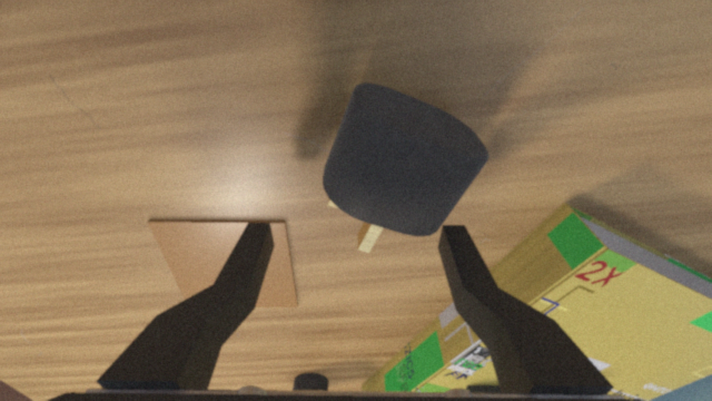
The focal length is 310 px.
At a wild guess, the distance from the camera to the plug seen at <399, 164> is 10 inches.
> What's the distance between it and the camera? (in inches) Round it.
3 inches.
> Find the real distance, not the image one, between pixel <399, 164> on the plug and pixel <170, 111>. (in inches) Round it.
3 inches.
